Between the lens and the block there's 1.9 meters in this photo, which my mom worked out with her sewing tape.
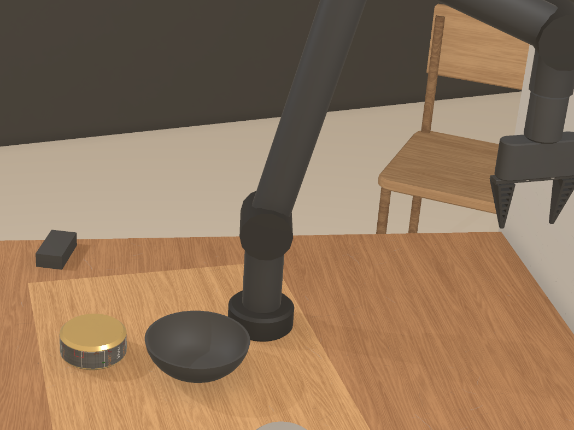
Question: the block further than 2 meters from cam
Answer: no

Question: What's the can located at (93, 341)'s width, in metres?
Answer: 0.1 meters wide.

